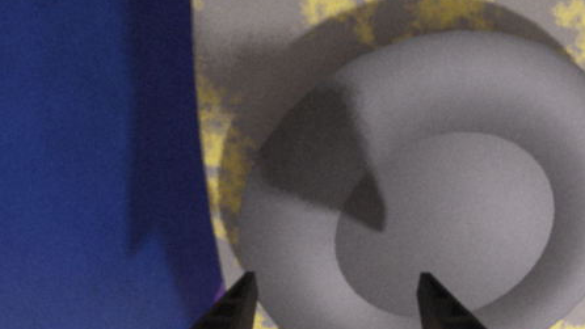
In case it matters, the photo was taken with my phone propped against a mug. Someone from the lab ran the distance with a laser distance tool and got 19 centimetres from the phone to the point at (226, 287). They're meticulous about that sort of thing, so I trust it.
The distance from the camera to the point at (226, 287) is 19 centimetres.
